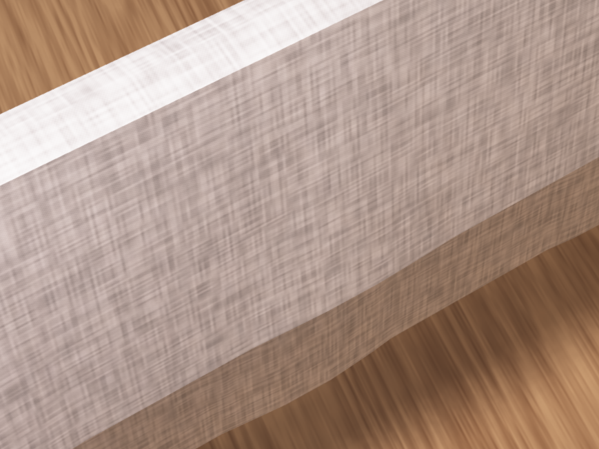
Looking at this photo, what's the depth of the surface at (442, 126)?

Approximately 0.383 m

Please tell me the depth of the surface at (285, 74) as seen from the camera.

Approximately 0.337 m

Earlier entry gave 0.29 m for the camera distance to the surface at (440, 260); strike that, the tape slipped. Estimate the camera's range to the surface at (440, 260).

Approximately 0.481 m

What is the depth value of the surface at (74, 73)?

Approximately 0.68 m

